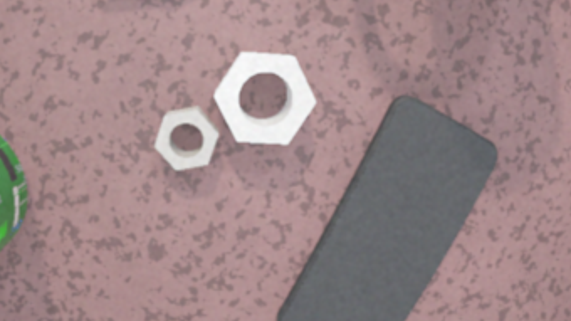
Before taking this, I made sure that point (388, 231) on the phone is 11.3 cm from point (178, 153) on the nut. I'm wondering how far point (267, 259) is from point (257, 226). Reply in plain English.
It comes to 2 cm.
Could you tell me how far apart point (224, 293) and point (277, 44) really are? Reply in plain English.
Straight line: 13.2 cm.
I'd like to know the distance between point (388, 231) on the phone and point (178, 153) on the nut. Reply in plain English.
11.3 cm
